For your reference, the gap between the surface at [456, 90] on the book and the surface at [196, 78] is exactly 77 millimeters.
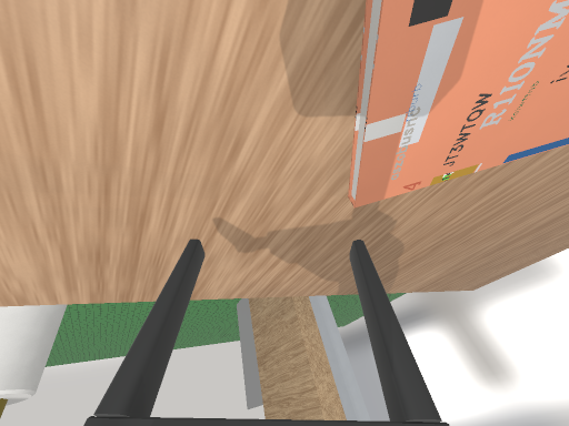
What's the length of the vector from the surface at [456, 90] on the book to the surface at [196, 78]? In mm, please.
I get 77 millimeters.
